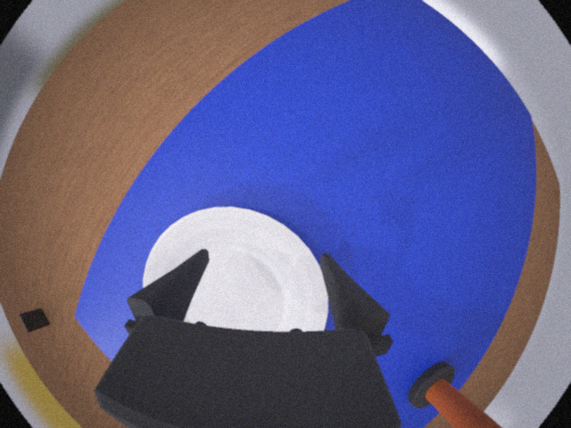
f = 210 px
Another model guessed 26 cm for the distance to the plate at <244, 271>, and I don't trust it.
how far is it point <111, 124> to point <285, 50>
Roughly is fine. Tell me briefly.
A string stretched from point <111, 124> to point <285, 50> would measure 171 cm.
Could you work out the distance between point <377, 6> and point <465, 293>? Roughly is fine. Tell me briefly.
Taking depth into account, point <377, 6> and point <465, 293> are 60 cm apart.
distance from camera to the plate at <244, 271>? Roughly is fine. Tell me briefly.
Seen from the camera, the plate at <244, 271> lies at a depth of 20 cm.
